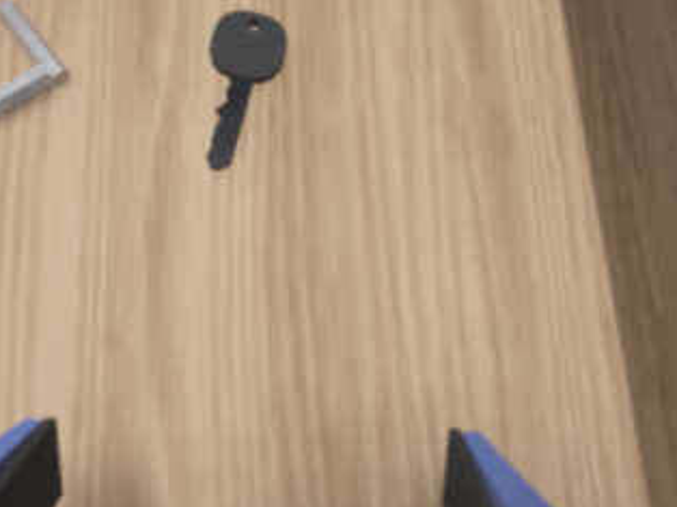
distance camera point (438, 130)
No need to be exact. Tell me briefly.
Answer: About 21cm.
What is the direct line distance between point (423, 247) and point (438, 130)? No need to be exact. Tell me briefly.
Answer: 4cm
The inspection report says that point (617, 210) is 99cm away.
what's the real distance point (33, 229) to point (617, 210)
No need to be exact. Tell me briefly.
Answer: Straight line: 95cm.
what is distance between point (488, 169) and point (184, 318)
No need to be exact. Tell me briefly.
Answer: I get 10cm.
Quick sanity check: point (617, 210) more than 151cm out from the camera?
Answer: no
